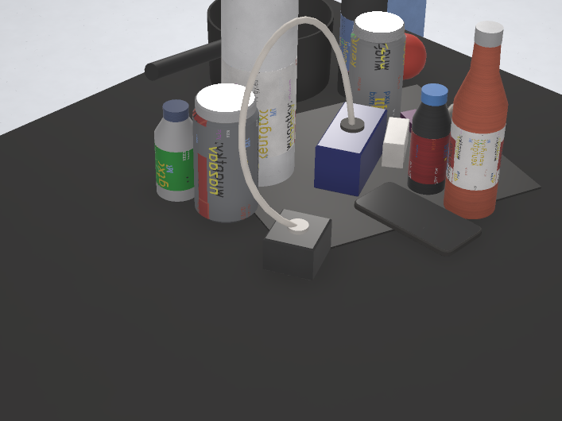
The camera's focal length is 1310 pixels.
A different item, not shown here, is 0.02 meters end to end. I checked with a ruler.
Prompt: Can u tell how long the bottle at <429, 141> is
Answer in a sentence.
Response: The longest visible dimension of the bottle at <429, 141> is 0.14 meters.

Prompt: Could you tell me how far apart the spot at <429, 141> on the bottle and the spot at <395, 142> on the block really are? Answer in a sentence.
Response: Taking depth into account, the spot at <429, 141> on the bottle and the spot at <395, 142> on the block are 0.08 meters apart.

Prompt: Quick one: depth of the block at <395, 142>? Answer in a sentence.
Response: The block at <395, 142> is at a depth of 1.58 meters.

